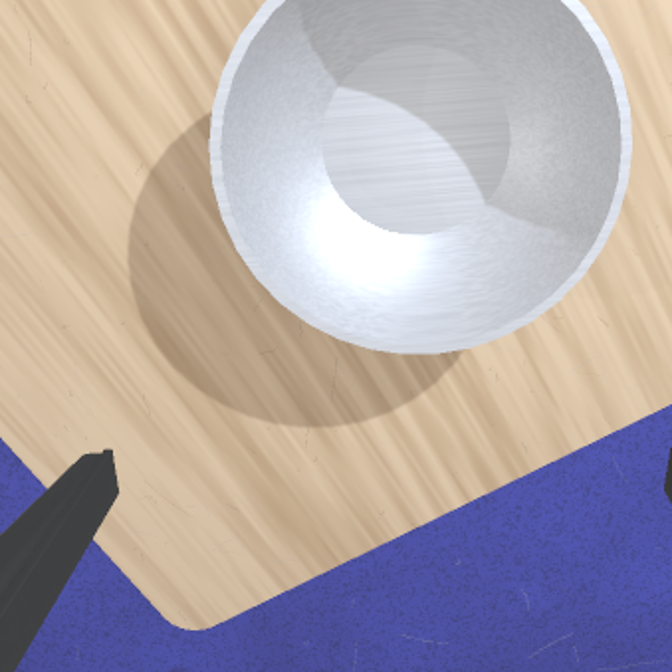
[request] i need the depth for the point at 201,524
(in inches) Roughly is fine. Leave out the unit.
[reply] 11
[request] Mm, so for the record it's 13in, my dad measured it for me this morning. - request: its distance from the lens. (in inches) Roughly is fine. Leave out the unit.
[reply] 13
